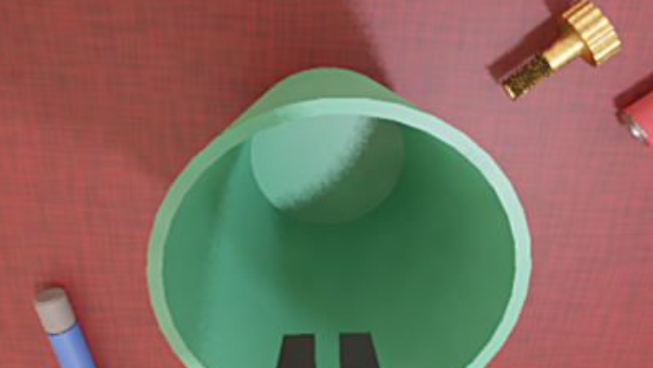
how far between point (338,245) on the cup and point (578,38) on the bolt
They're about 96 mm apart.
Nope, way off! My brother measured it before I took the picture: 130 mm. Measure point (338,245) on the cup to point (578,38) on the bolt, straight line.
It comes to 130 mm.
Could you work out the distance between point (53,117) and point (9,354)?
Straight line: 136 mm.
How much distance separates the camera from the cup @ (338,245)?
265 mm from the camera.
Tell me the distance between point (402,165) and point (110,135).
I get 131 mm.
